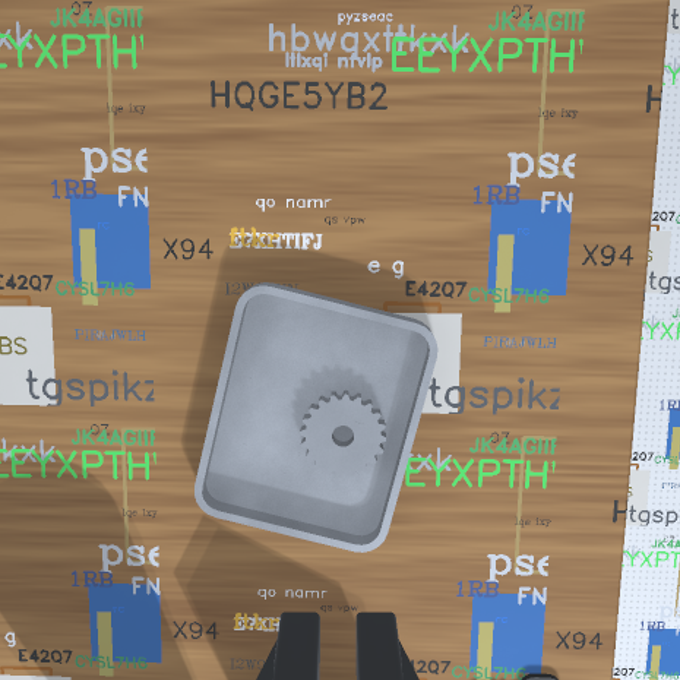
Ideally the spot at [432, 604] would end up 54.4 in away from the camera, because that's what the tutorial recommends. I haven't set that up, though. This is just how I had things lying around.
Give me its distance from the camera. 16.8 in
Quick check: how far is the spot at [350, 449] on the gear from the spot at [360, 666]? 11.5 in
